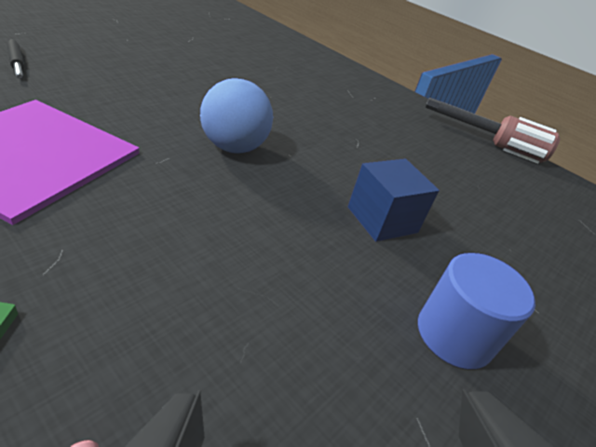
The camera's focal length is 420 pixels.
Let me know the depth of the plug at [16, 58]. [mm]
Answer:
286 mm
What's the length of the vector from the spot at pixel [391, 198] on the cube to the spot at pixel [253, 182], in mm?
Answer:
80 mm
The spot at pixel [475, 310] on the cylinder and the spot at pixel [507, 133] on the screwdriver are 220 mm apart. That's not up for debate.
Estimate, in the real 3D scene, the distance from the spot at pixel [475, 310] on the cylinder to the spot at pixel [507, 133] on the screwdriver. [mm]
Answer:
220 mm
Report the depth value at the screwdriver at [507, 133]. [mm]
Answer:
324 mm
